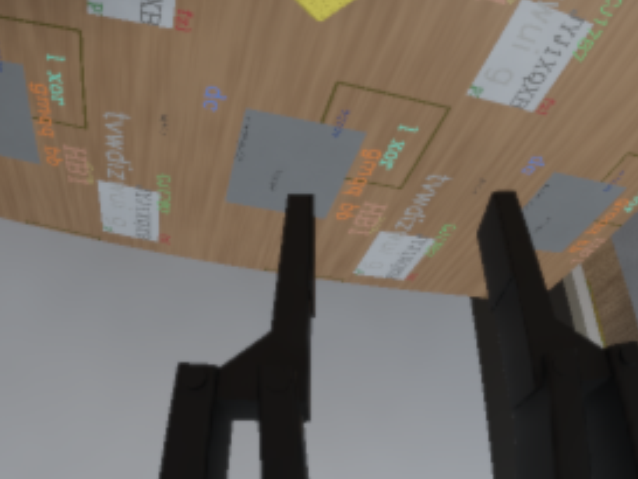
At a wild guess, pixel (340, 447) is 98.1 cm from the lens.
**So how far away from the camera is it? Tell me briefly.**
Close to 58.9 cm.

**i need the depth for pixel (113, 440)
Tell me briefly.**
Looks like 52.4 cm.

